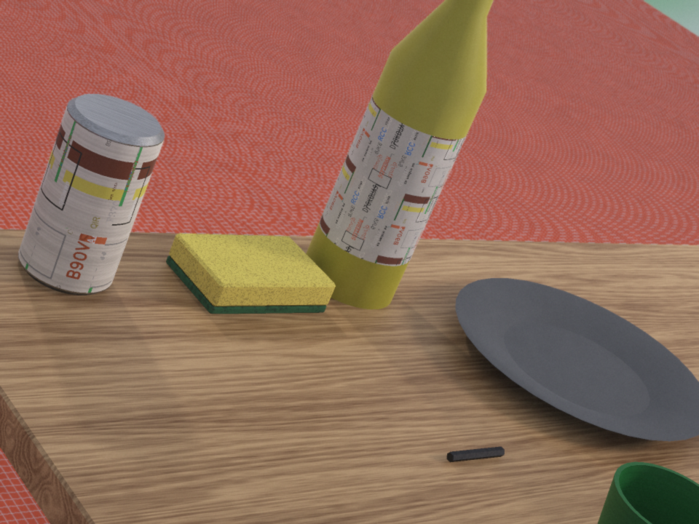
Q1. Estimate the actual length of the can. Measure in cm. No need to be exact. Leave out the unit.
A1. 13

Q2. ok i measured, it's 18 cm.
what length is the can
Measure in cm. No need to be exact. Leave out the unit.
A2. 18

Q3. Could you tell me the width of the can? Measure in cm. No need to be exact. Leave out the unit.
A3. 9

